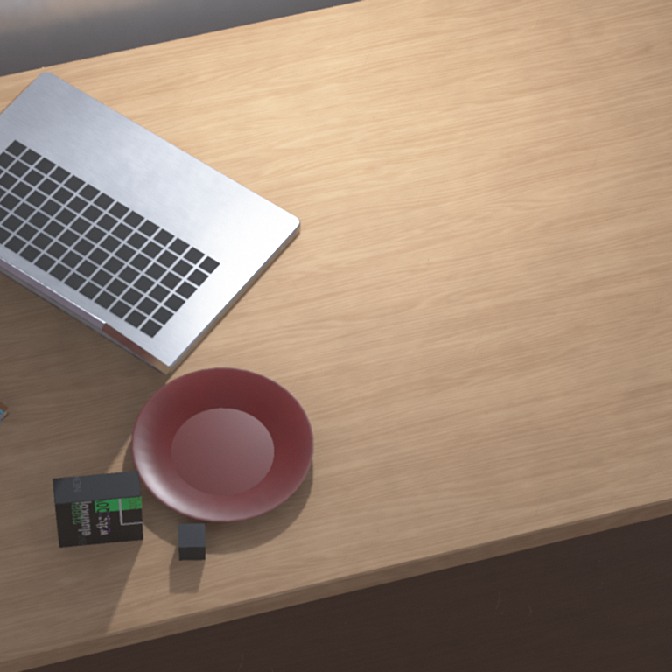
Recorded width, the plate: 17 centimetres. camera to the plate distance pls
Roughly 269 centimetres
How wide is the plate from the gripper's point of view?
17 centimetres
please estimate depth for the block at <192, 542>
Roughly 261 centimetres
